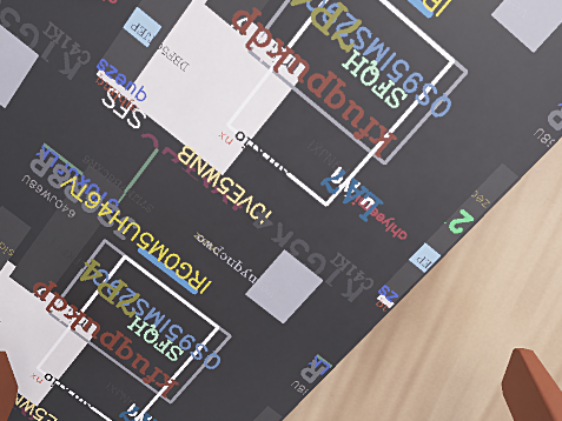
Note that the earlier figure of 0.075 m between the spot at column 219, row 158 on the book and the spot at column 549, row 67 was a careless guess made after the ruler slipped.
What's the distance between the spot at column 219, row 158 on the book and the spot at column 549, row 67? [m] Estimated: 0.066 m.
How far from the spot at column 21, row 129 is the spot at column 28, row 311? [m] Approximately 0.042 m.
